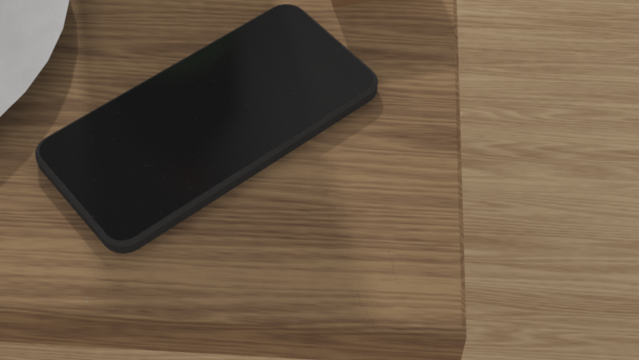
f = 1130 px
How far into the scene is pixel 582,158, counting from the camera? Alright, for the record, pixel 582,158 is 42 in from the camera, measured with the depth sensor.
42 in.
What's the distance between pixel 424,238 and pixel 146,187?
3.6 in.
